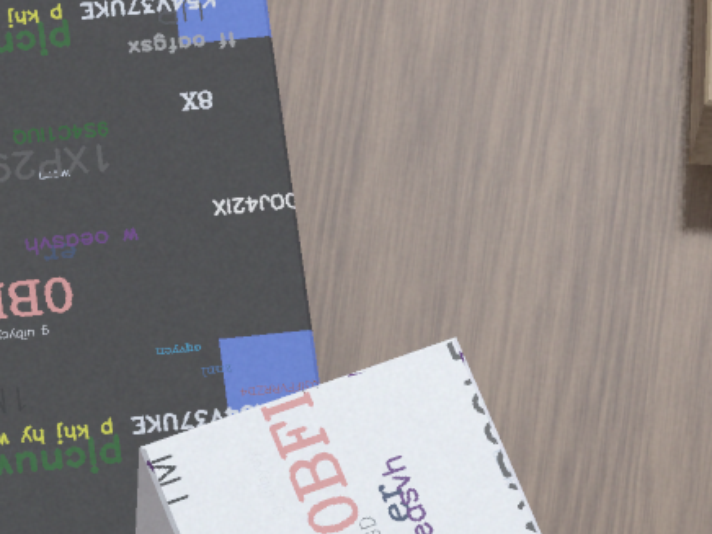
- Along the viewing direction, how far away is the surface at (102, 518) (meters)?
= 1.153
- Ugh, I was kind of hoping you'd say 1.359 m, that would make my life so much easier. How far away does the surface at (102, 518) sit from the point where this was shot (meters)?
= 1.153
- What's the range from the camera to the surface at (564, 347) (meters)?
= 1.246
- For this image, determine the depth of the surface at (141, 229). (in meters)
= 1.179
